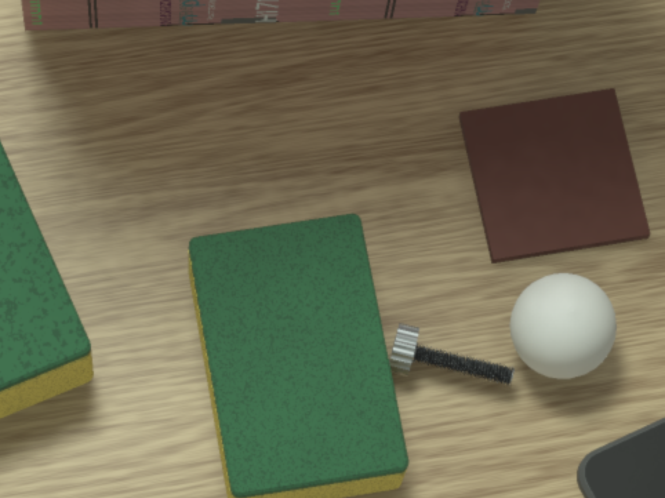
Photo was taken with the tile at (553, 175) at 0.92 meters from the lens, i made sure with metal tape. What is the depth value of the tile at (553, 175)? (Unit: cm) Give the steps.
Depth ≈ 92.0 cm (your figure)
There's nothing to calculate: the depth is 92.0 cm.
